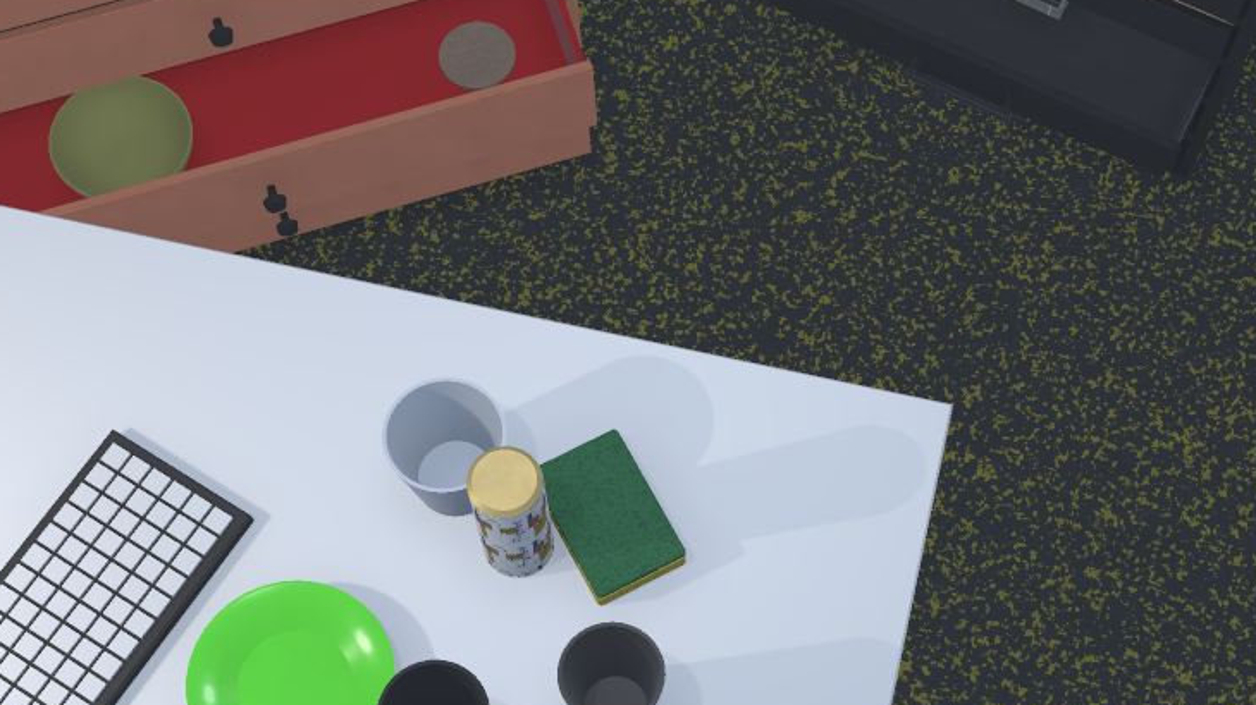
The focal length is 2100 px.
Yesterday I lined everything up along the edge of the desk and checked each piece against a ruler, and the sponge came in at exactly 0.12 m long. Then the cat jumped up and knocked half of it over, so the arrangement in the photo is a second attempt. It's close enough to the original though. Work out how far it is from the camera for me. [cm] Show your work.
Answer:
Actual span = 12.0 cm (as stated)
Opposite edges: (572, 450), (645, 584)
Apparent span = sqrt((645 - 572)**2 + (584 - 450)**2) = 153 px
Depth = focal length * actual span / apparent span = 2100 * 12.0 / 153 = 164.7 cm
